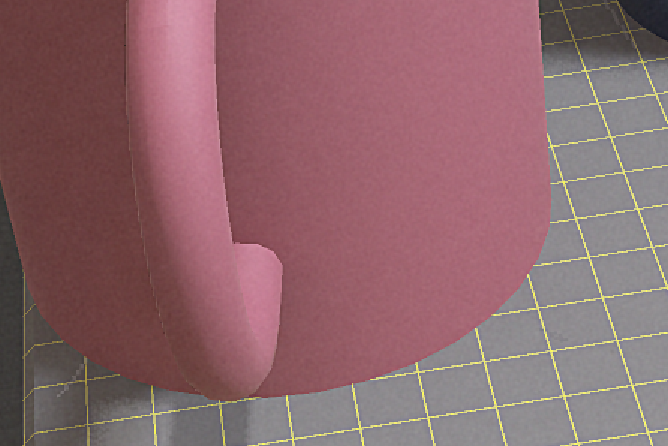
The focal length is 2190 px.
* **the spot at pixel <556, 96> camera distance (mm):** 352
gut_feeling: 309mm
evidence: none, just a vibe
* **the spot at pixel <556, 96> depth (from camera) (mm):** 352
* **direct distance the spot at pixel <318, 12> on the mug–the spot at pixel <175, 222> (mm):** 41
